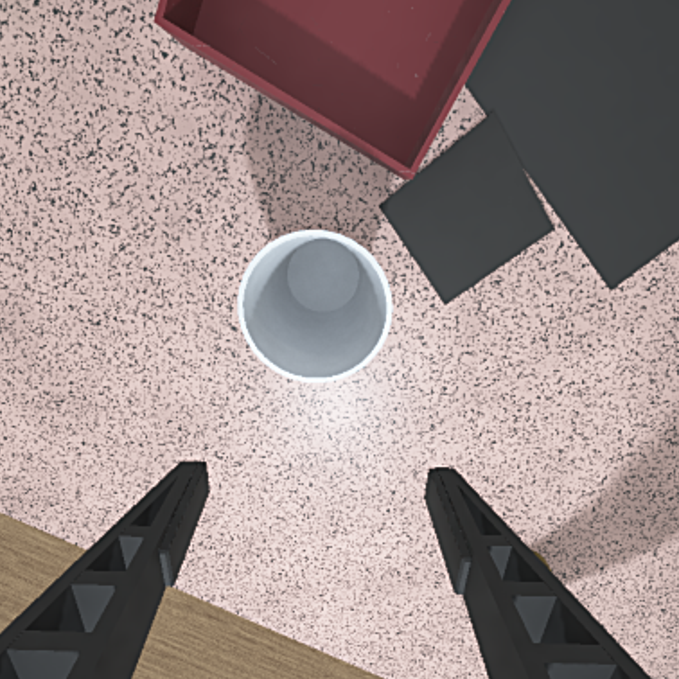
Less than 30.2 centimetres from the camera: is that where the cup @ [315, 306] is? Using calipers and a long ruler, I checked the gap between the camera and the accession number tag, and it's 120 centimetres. No.
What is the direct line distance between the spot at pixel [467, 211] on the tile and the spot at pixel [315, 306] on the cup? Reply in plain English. My estimate is 13.6 centimetres.
